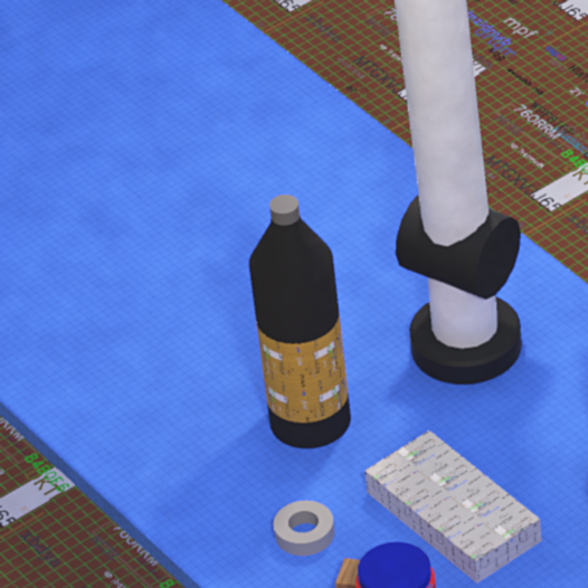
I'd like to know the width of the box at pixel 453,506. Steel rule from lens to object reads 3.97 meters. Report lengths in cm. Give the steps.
Depth ≈ 397.0 cm, as given
Endpoints: (425, 539), (481, 472)
Size in pixels = √((481 − 425)² + (539 − 472)²) = 87 px
Focal length ≈ 3690 px
Actual size = depth × size in pixels / focal length = 397.0 × 87 / 3690 = 9.4 cm
